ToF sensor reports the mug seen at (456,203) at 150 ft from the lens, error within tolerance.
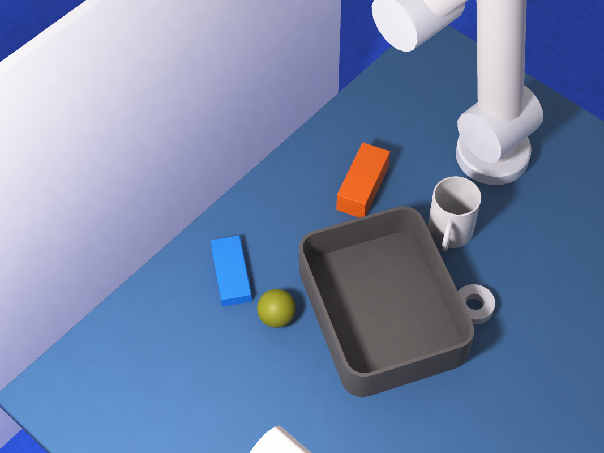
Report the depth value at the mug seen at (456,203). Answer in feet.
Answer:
150 ft can't be right. It looks like about 6 ft.
